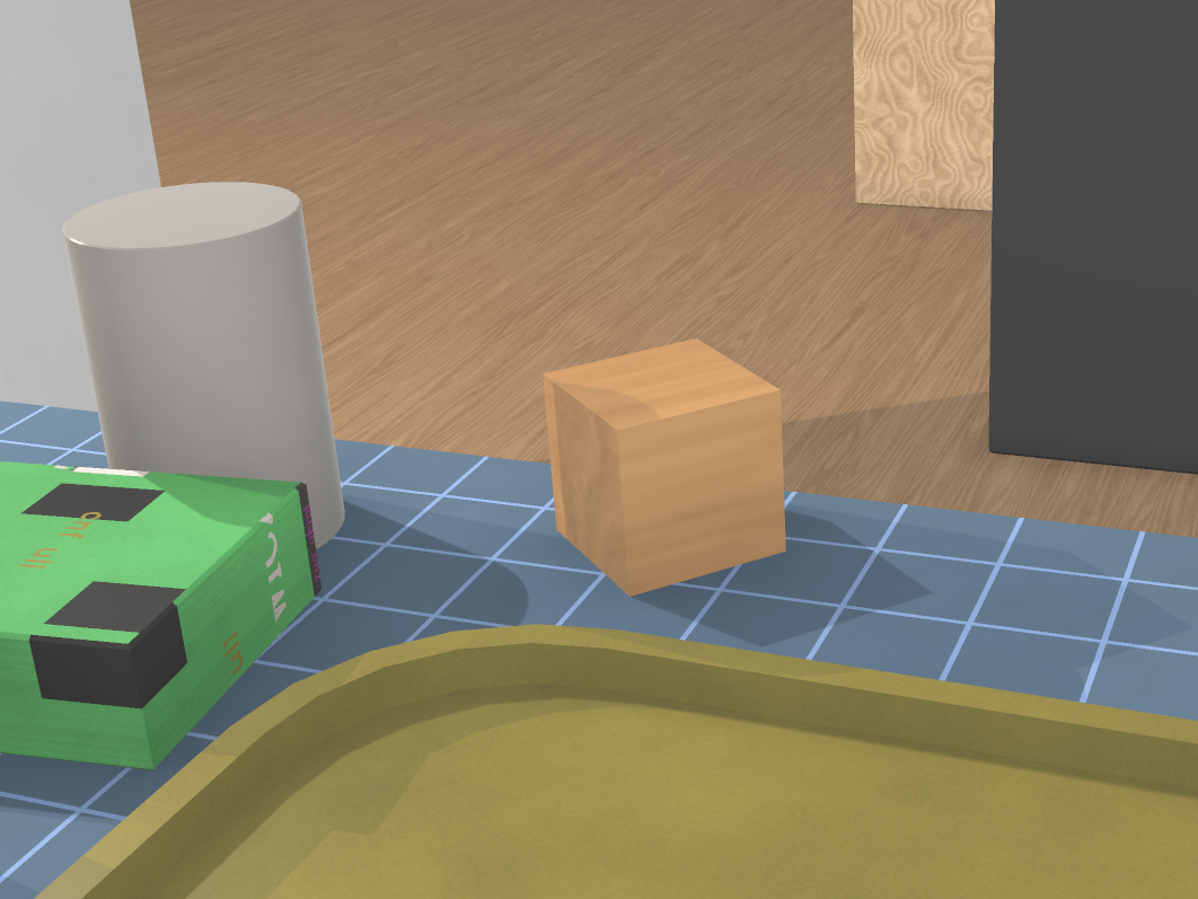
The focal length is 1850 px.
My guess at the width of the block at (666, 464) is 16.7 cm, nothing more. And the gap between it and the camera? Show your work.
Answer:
Actual size ~ 5.4 cm
Opposite edges: (551, 477), (782, 456)
Apparent size = sqrt((782 - 551)**2 + (477 - 456)**2) = 232 px
Depth = focal length * actual size / apparent size = 1850 * 5.4 / 232 = 43.1 cm
